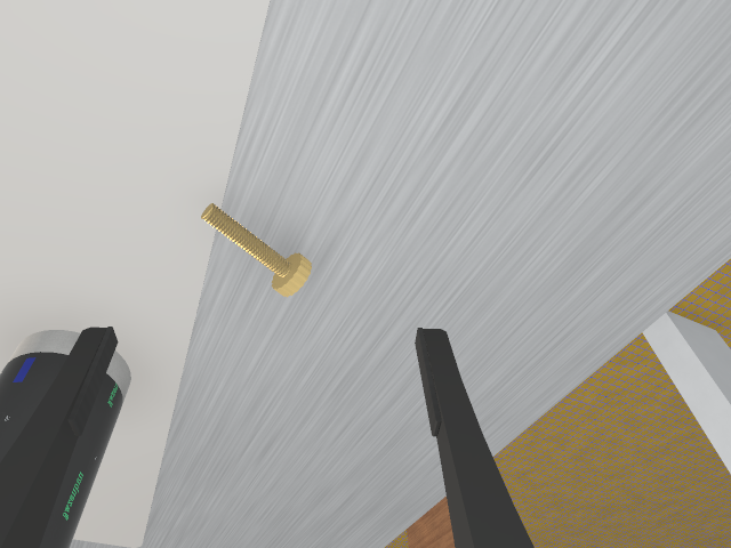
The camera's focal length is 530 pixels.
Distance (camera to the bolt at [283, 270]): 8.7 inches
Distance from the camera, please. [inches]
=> 8.7 inches.
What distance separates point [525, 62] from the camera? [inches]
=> 7.3 inches.
